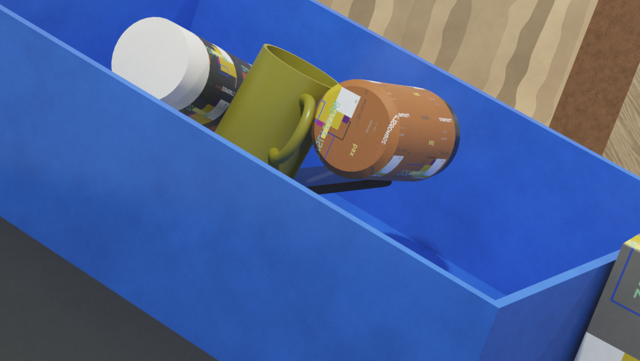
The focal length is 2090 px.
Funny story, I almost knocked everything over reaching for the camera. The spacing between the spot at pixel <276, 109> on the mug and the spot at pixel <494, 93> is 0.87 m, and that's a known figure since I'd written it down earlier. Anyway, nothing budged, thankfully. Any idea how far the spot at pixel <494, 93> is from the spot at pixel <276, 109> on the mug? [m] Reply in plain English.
0.87 m, going by the figure you gave.
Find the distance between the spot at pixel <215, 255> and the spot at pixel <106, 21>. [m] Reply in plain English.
It comes to 0.51 m.
